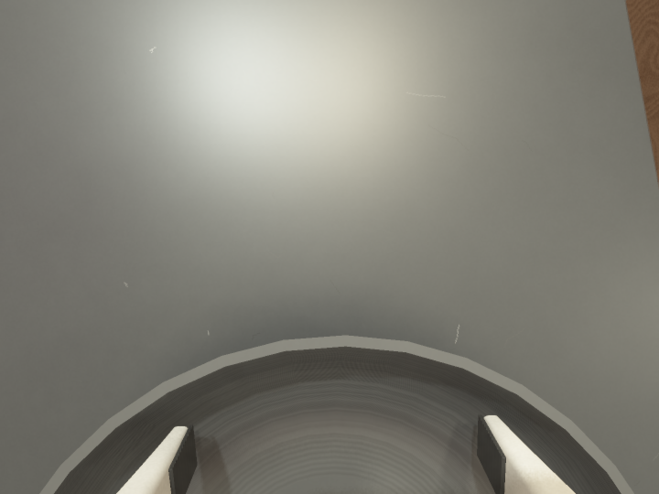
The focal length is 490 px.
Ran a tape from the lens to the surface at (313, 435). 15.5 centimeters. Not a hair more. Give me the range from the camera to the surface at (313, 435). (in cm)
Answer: 15.5 centimeters
